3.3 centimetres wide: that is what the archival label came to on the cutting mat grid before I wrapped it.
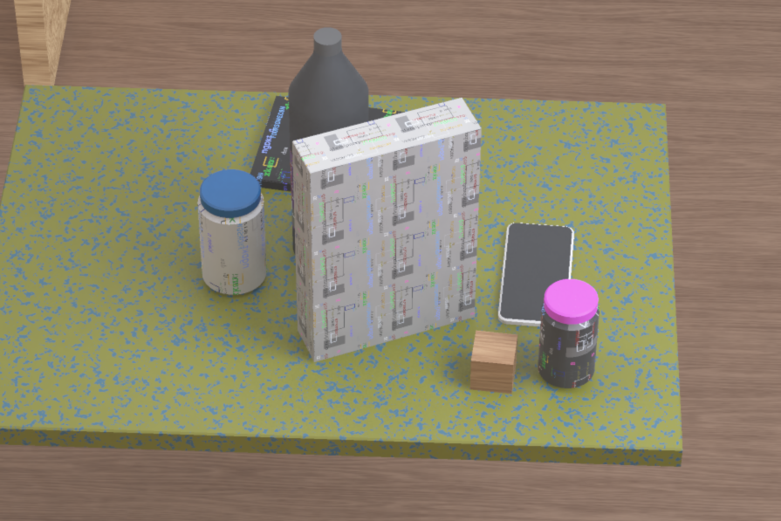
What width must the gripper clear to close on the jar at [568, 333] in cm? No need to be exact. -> 6 centimetres
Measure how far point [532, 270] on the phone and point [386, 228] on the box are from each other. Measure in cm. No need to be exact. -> 26 centimetres
